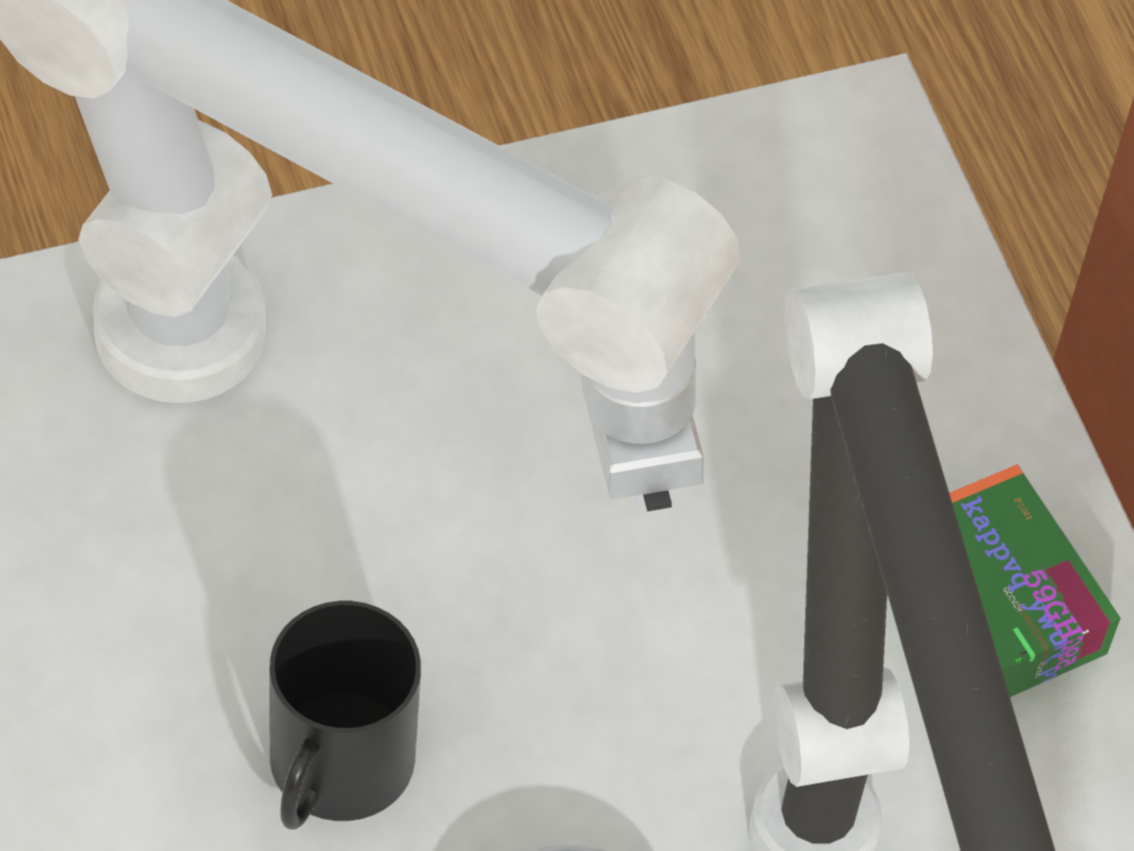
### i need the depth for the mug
About 2.36 m.

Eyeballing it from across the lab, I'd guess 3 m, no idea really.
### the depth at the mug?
About 2.36 m.

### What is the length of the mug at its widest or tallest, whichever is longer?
About 0.14 m.

